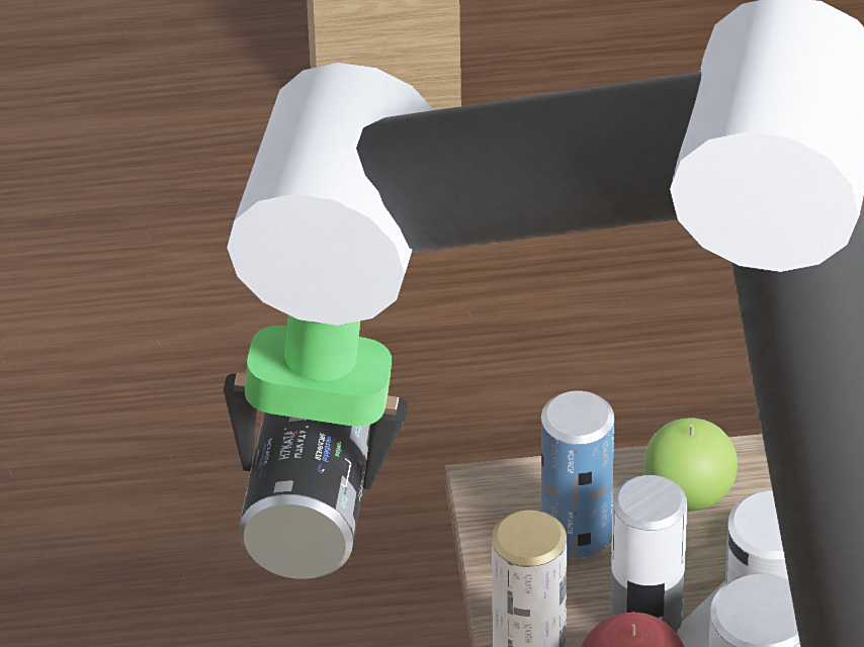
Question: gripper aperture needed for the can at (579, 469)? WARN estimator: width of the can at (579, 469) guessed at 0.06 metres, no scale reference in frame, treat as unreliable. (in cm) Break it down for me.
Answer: Distance ~ 322.7 cm
Opposite edges: (541, 475), (612, 475)
Size in the image = 612 - 541 = 71 px
Focal length ~ 4410 px
True size = distance * size in the image / focal length = 322.7 * 71 / 4410 = 5.2 cm
